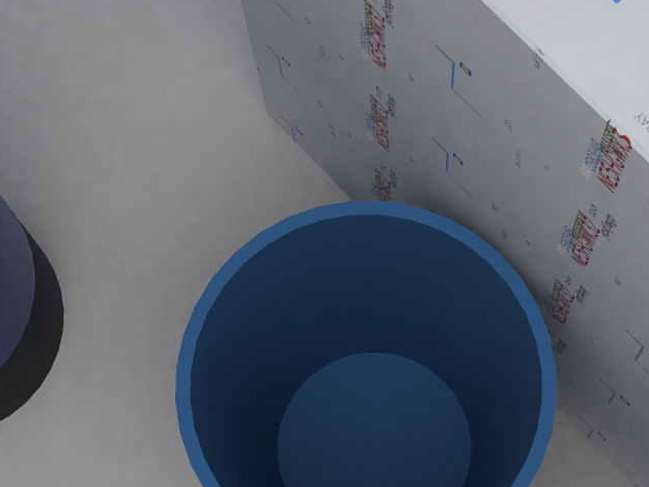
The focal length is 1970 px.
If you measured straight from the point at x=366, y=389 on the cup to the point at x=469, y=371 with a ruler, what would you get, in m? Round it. about 0.04 metres
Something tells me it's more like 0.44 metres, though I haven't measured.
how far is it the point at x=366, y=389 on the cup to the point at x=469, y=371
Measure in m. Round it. about 0.04 metres
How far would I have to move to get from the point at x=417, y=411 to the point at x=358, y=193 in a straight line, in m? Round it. about 0.06 metres
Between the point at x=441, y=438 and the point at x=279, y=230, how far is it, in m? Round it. about 0.1 metres
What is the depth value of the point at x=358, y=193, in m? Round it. about 0.49 metres
